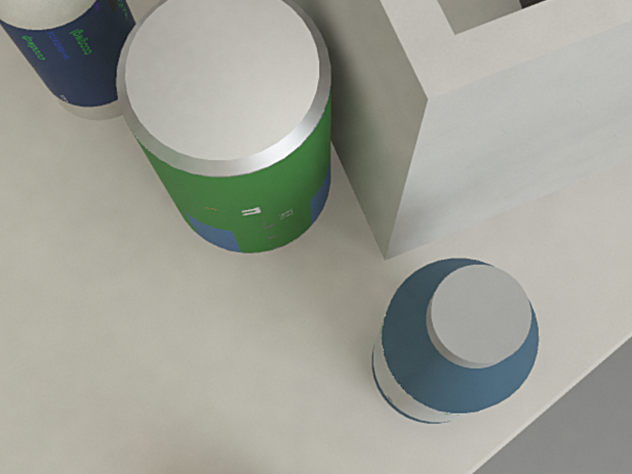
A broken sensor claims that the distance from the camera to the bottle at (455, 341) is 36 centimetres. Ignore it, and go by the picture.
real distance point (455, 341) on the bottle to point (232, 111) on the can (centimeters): 10.6
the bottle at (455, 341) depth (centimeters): 23.8
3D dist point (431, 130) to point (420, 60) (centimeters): 2.6
